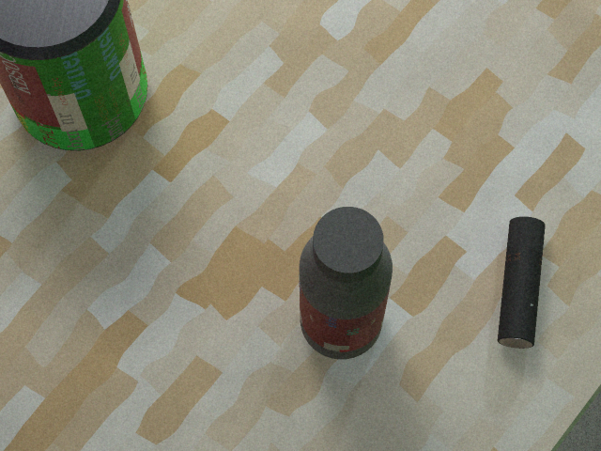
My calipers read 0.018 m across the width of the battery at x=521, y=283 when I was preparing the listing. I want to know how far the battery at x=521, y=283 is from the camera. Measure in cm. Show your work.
Actual size = 1.8 cm (your figure)
Edges: (503, 280), (539, 284)
Size in pixels = √((539 − 503)² + (284 − 280)²) = 36 px
Focal length ≈ 1260 px
Distance = focal length × actual size / size in pixels = 1260 × 1.8 / 36 = 63.0 cm
